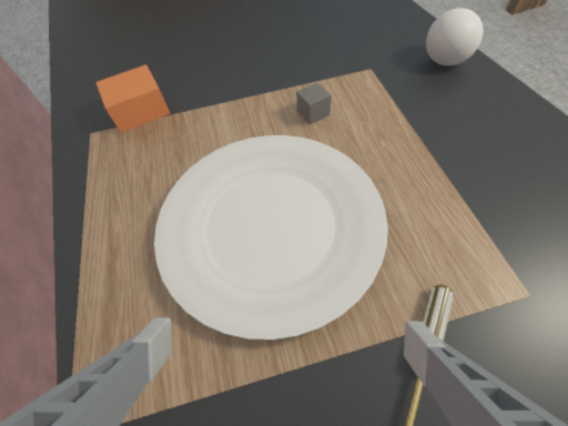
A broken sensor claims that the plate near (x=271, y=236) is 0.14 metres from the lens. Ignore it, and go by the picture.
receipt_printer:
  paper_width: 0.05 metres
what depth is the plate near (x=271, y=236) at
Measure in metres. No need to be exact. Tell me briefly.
The plate near (x=271, y=236) sits 0.32 metres from the camera.
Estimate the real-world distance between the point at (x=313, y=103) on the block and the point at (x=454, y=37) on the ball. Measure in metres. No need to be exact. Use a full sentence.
The segment joining the point at (x=313, y=103) on the block and the point at (x=454, y=37) on the ball has a length of 0.2 metres.
